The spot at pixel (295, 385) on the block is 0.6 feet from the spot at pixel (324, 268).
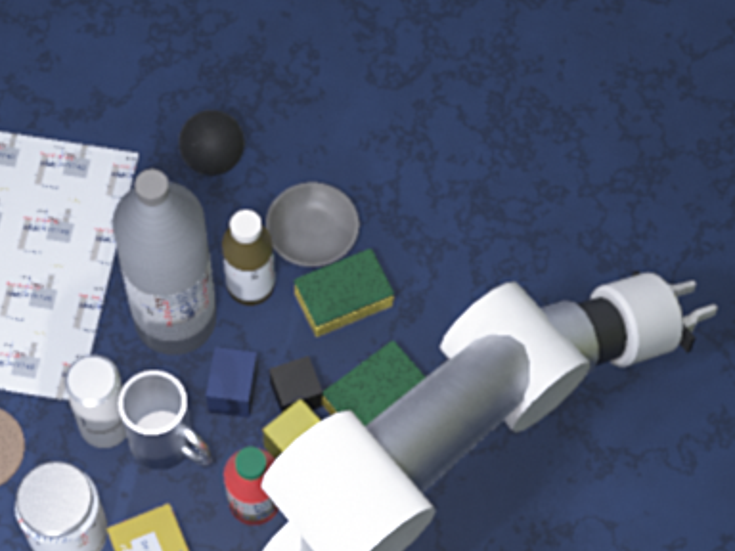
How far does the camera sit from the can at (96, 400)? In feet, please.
7.9 feet
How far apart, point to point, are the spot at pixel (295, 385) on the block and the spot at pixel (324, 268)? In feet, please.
0.6 feet
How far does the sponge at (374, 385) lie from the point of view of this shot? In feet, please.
8.4 feet
